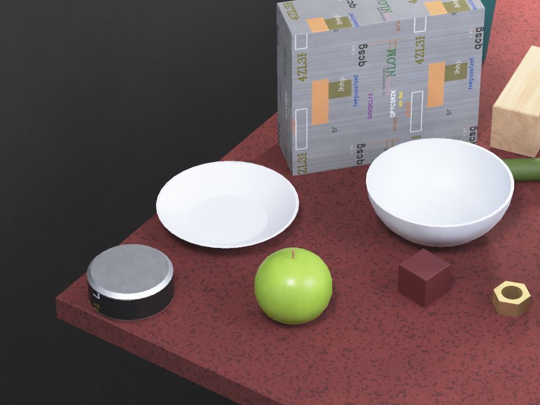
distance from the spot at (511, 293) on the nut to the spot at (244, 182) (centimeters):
32
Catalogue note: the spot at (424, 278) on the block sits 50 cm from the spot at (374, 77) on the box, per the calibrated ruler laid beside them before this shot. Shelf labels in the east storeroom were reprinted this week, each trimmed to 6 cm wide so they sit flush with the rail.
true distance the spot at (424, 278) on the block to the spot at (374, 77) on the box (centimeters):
50
